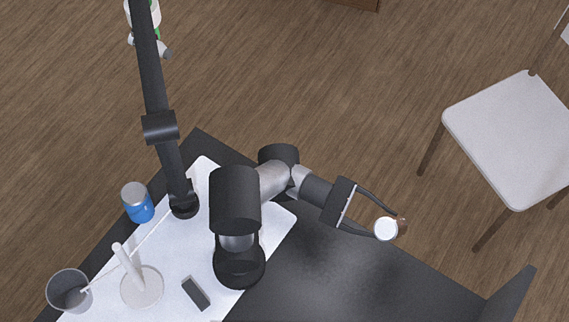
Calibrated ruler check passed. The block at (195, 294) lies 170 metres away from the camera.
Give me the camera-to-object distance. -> Roughly 1.51 metres. The 170 metres figure must have the wrong number or unit.
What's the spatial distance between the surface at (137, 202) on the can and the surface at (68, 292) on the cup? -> Close to 0.25 metres.
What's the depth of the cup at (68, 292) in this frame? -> 1.39 metres, roughly.
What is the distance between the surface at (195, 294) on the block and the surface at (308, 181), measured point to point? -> 0.39 metres
